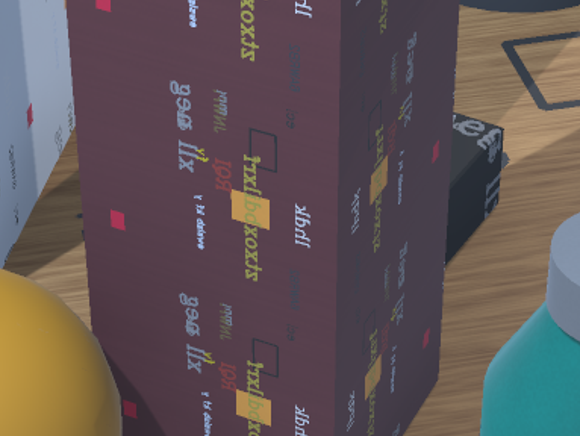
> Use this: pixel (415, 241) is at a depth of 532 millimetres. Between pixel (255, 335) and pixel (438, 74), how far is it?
Approx. 80 millimetres
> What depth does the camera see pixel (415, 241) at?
532 millimetres
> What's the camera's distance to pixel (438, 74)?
Approx. 512 millimetres
